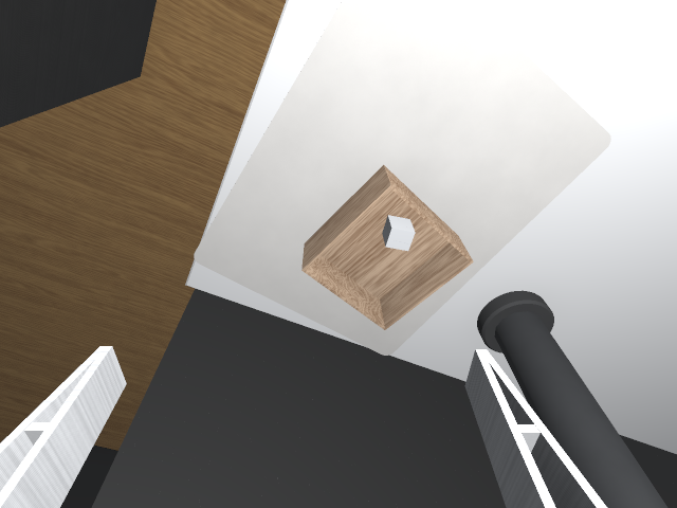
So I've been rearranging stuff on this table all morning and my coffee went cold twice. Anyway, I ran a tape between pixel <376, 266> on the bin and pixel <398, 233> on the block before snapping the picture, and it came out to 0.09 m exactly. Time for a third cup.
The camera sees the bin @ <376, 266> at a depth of 0.6 m.
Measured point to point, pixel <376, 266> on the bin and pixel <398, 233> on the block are 0.09 m apart.
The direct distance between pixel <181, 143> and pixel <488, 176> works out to 1.21 m.
